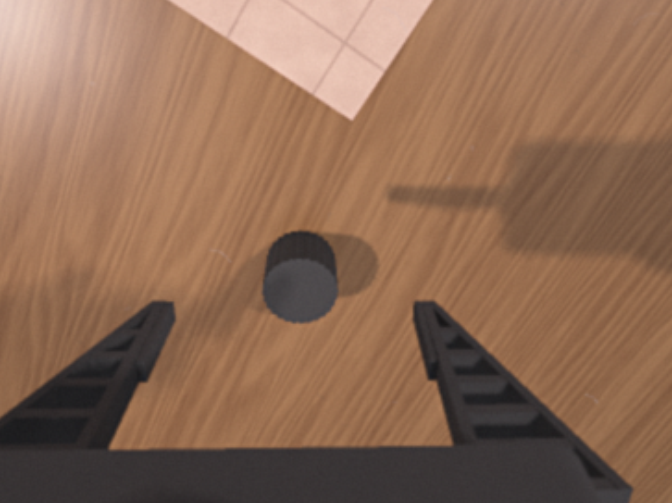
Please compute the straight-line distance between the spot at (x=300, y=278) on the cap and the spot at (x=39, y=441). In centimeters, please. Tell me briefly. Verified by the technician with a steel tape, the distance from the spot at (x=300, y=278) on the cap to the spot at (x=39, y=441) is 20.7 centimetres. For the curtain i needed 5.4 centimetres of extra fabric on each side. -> Straight line: 20.7 cm.
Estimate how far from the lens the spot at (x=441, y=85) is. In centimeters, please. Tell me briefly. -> The depth is 35.8 cm.
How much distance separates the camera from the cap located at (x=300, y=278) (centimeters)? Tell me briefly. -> It's 36.6 cm away.
